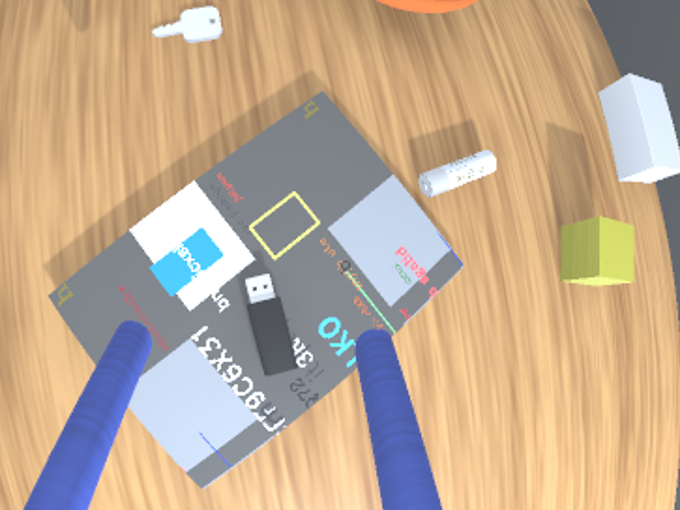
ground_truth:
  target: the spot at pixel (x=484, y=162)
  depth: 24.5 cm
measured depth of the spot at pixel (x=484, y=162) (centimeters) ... 24.5
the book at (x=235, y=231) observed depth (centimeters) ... 21
